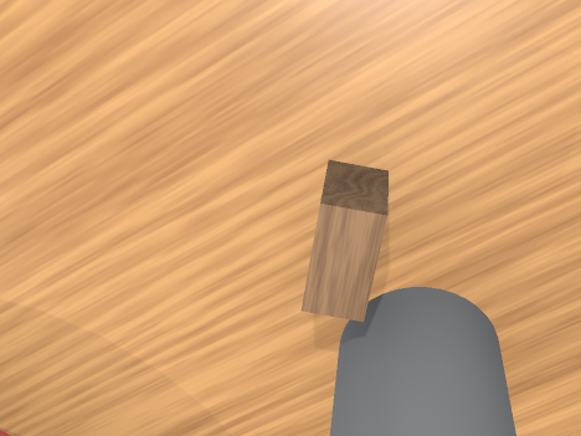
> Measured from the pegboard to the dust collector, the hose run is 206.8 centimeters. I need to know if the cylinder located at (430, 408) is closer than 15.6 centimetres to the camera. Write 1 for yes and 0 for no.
0
